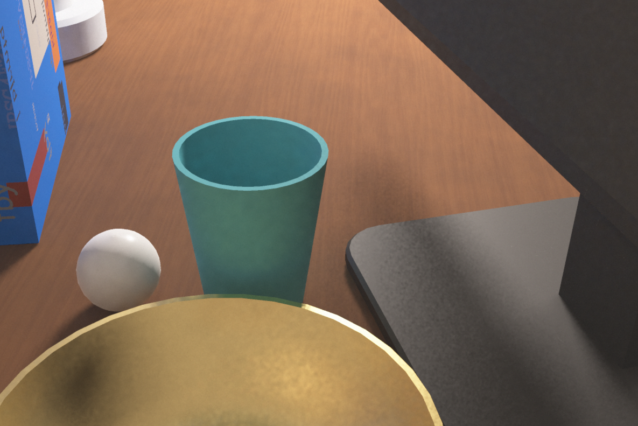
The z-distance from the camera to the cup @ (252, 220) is 365 millimeters.
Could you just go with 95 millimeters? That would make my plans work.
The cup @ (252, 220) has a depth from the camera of 365 millimeters.
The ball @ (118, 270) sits 393 millimeters from the camera.
